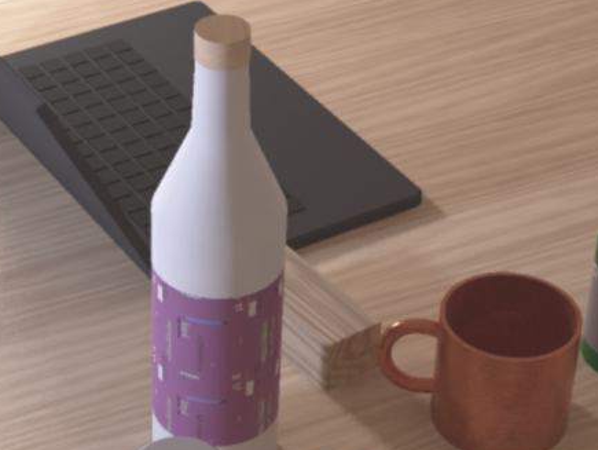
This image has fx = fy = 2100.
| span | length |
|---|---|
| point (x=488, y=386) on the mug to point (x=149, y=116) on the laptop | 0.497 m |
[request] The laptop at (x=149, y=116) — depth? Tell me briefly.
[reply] It's 1.853 m away.
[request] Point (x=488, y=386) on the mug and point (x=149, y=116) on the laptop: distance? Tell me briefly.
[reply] That's given as 0.497 m.
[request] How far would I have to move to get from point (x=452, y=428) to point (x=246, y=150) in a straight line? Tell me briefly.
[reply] It comes to 0.304 m.
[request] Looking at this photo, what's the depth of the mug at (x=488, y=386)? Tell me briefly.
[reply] That's 1.49 m.
